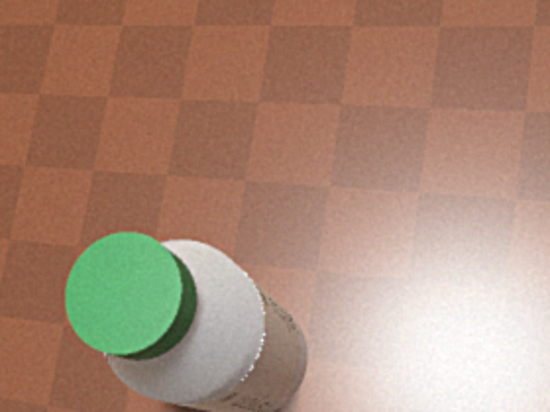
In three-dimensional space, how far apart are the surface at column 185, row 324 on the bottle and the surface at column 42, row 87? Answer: Approx. 21.1 cm.
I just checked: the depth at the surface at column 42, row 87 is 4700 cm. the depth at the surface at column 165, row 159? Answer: Approx. 34.7 cm.
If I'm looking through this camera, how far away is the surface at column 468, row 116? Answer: Approx. 32.6 cm.
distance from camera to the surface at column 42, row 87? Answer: 4700 cm can't be right. It looks like about 37 cm.
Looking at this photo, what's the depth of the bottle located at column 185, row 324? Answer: Approx. 19.6 cm.
